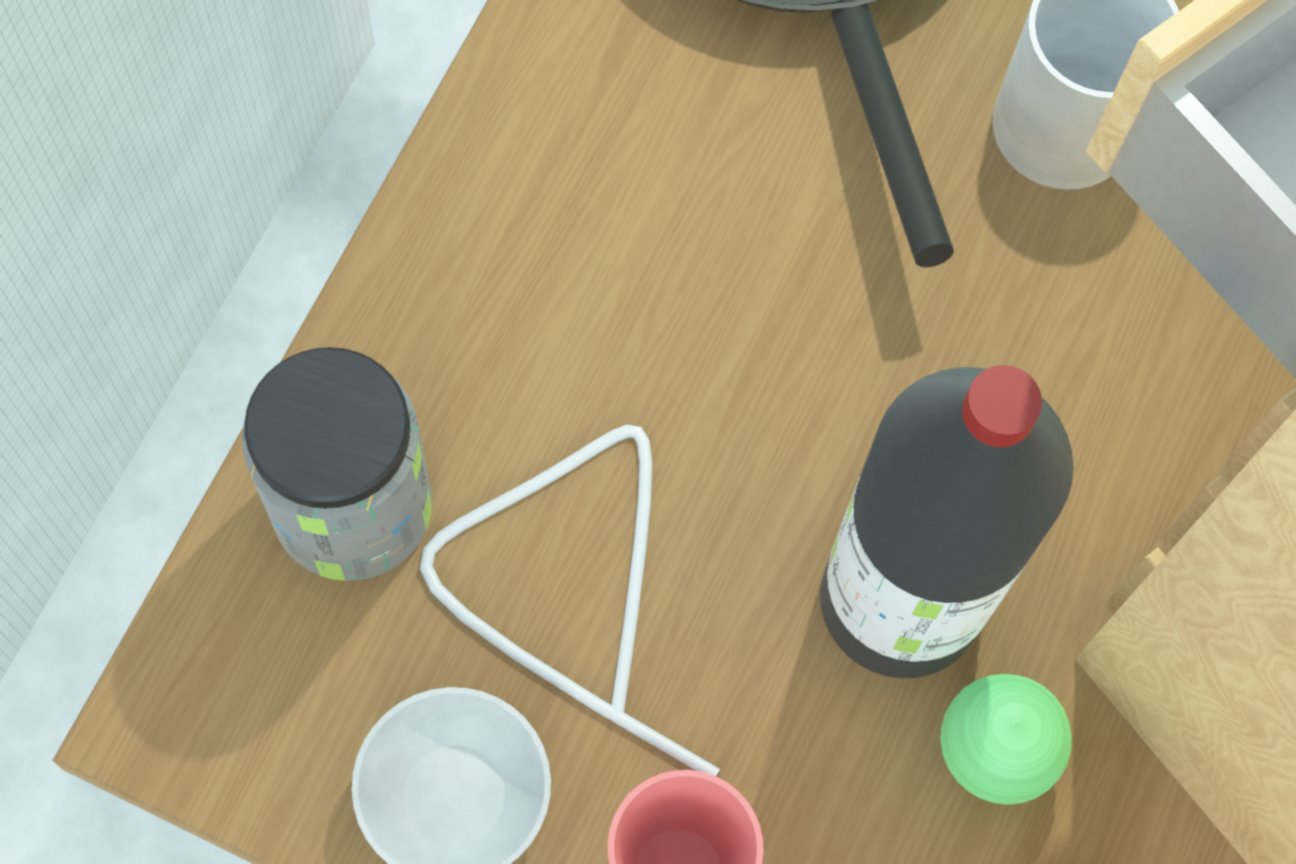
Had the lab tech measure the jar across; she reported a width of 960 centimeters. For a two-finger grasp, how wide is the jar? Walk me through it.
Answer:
960 centimeters can't be right, so I'll go by the picture.
Distance from the camera ~ 110.9 cm
Edge pixels: (260, 497), (418, 429)
Size in pixels = sqrt((418 - 260)**2 + (497 - 429)**2) = 172 px
Focal length ~ 2280 px
Real size = distance from the camera * size in pixels / focal length = 110.9 * 172 / 2280 = 8.4 cm
